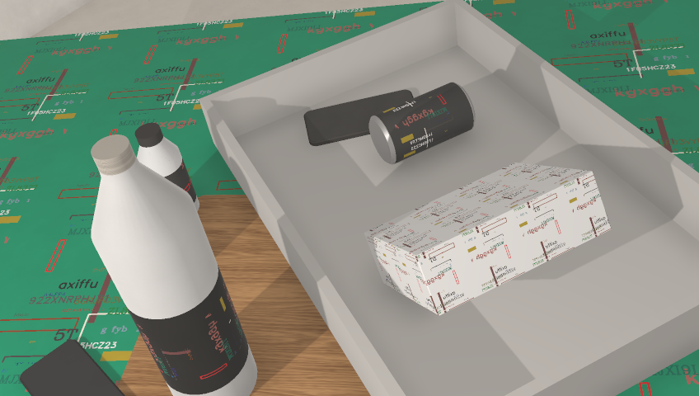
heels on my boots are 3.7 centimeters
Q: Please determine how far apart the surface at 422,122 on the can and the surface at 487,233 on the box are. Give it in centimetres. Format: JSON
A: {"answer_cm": 27.8}
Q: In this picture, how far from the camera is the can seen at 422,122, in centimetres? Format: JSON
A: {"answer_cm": 100.1}
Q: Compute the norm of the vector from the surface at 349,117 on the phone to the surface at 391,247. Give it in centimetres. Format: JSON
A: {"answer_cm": 34.9}
